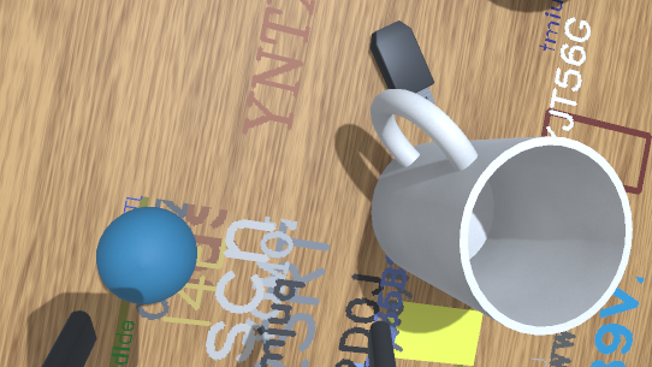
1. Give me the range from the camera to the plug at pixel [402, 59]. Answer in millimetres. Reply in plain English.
The camera sees the plug at pixel [402, 59] at a depth of 238 mm.
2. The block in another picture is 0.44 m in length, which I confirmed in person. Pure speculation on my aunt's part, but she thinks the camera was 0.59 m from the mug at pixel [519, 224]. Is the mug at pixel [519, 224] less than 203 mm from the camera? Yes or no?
No.
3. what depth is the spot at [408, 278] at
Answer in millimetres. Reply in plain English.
The camera is separated from the spot at [408, 278] by 255 mm.
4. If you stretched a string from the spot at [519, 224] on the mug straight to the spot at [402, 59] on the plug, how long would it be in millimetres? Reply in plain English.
Measured in 3D, the distance from the spot at [519, 224] on the mug to the spot at [402, 59] on the plug is 98 mm.
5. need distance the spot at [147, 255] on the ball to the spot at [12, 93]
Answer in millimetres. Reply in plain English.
Measured in 3D, the distance from the spot at [147, 255] on the ball to the spot at [12, 93] is 95 mm.
